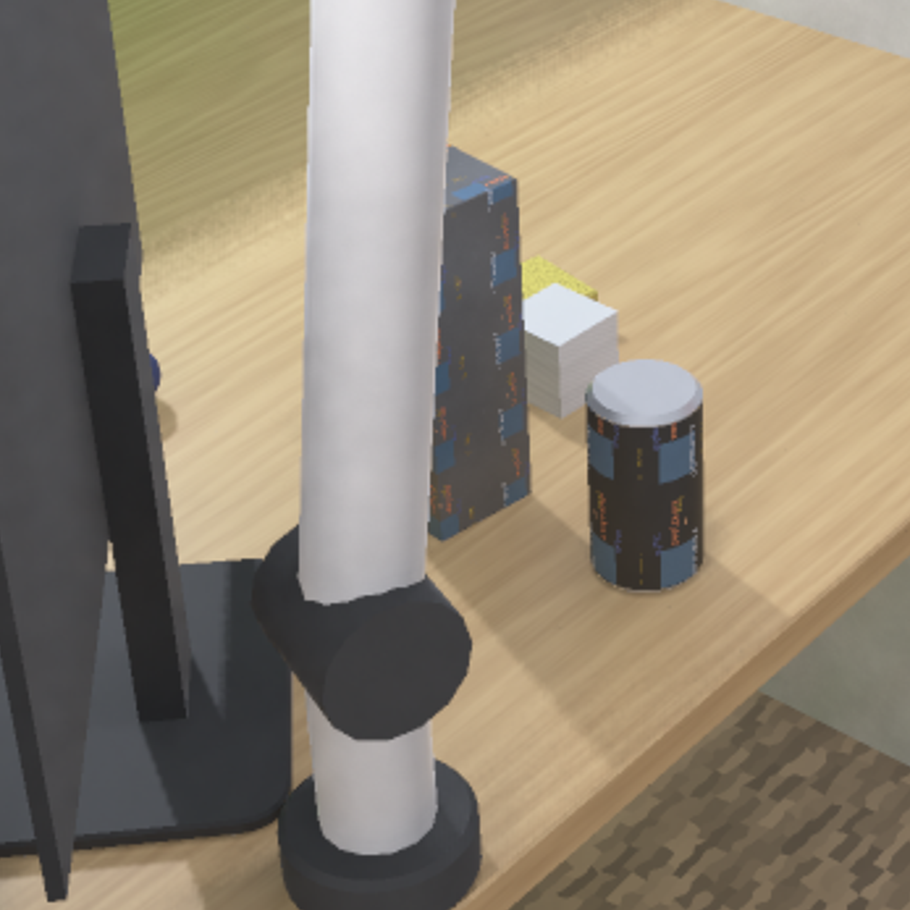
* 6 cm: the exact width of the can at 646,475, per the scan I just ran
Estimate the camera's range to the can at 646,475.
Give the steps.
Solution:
True span = 6.0 cm (as stated)
Edges: (588, 475), (701, 475)
Span in pixels = 701 − 588 = 113 px
Focal length ≈ 2360 px
Distance = focal length × true span / span in pixels = 2360 × 6.0 / 113 = 125.3 cm
